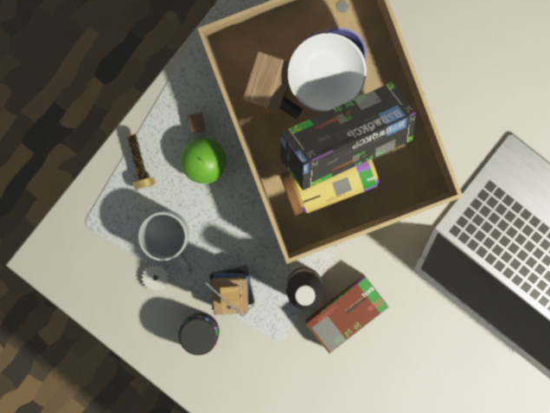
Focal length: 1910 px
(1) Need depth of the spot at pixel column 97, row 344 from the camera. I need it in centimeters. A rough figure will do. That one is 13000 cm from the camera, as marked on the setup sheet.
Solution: About 384 cm, going by the photo. Is 13000 cm a typo?
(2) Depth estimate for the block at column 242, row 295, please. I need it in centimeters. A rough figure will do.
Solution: About 304 cm from the camera.
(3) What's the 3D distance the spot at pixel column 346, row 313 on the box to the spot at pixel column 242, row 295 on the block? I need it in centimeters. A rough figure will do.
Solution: 20 cm or so.
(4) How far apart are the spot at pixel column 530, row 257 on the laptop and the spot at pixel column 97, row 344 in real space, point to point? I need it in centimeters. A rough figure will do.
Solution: Looks like 104 cm.
